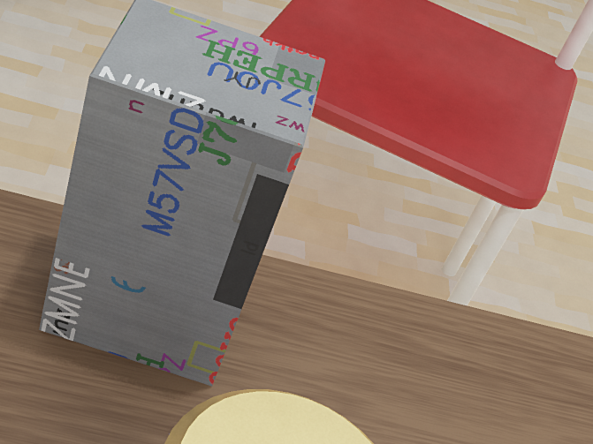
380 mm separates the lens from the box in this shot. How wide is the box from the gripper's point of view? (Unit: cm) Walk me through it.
Depth ≈ 38.0 cm (given)
Opposite edges: (73, 157), (273, 224)
Span in the image = √((273 - 73)² + (224 - 157)²) = 211 px
Focal length ≈ 1030 px
Actual span = depth · span in the image / focal length = 38.0 · 211 / 1030 = 7.8 cm
